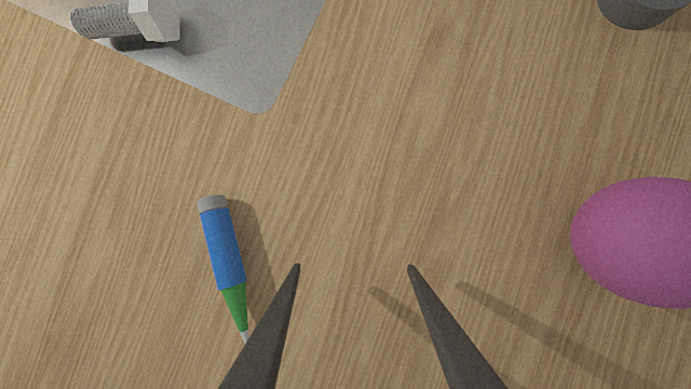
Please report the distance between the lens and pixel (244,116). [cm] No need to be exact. roughly 21 cm
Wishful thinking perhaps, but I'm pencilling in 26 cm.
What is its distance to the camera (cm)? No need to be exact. roughly 21 cm
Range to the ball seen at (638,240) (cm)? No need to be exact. roughly 13 cm
